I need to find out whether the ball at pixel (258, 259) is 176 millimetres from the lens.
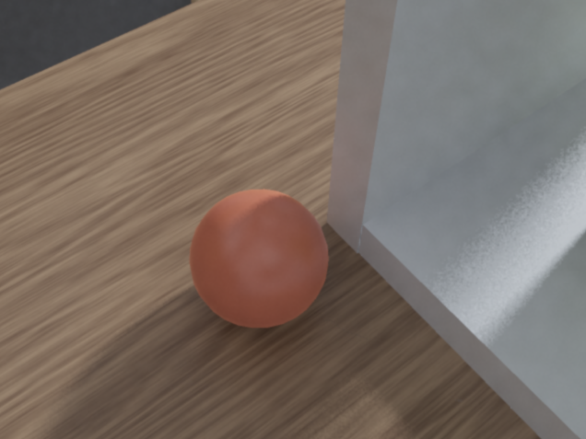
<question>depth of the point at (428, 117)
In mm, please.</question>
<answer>186</answer>
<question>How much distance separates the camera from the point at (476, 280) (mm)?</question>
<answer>196</answer>
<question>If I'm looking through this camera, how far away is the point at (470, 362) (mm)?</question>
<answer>195</answer>
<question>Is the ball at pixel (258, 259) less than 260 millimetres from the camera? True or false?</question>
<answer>true</answer>
